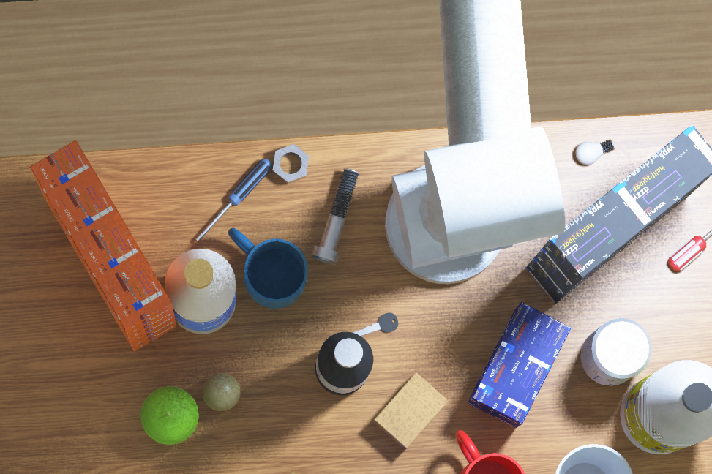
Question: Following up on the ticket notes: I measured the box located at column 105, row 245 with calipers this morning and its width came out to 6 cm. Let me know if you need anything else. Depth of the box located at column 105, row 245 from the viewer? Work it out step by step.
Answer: Real size = 6.0 cm (as stated)
Edges: (81, 259), (129, 231)
Apparent size = sqrt((129 - 81)**2 + (259 - 231)**2) = 56 px
Focal length ~ 3200 px
Depth = focal length * real size / apparent size = 3200 * 6.0 / 56 = 342.9 cm
